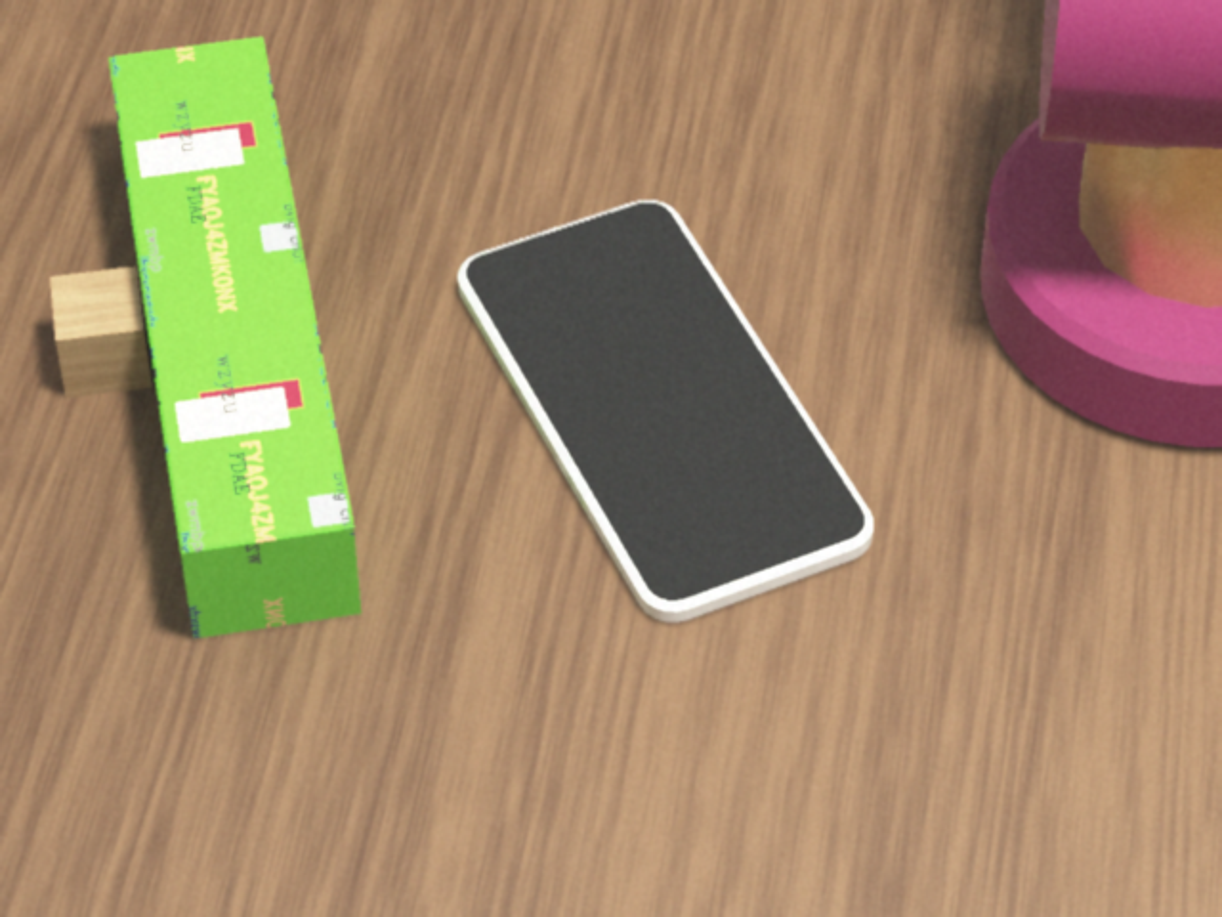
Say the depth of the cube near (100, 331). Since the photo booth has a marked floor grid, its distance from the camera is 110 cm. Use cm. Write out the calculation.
Distance from the camera ≈ 110.0 cm (from the question)
Answer: 110.0 cm
